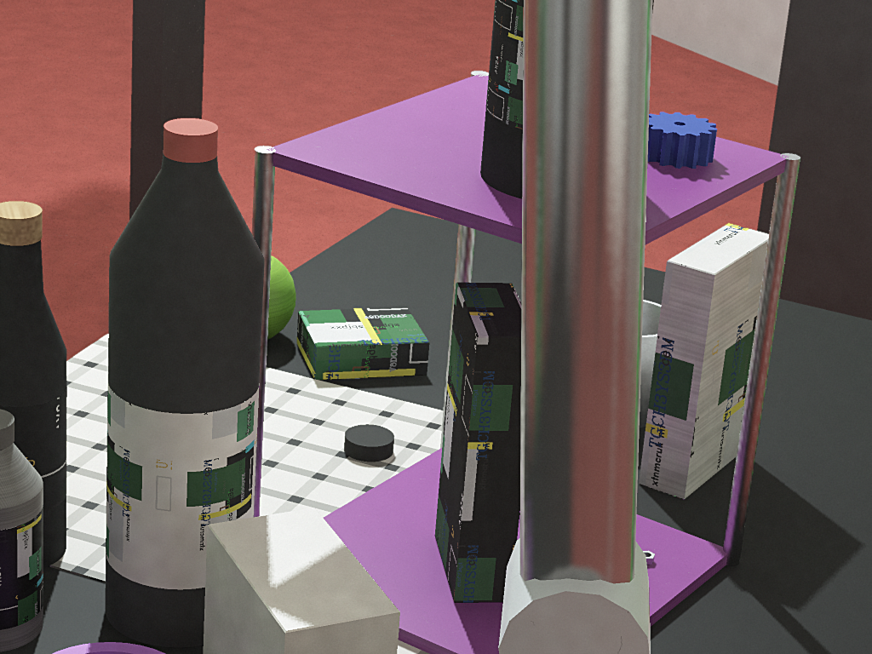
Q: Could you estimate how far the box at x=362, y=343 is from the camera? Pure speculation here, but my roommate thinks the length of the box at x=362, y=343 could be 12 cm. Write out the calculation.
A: Real size ≈ 10.3 cm
Edge pixels: (298, 346), (427, 340)
Size in the image = sqrt((427 - 298)^2 + (346 - 340)^2) = 129 px
Focal length ≈ 2090 px
Depth = focal length * real size / size in the image = 2090 * 10.3 / 129 = 166.9 cm
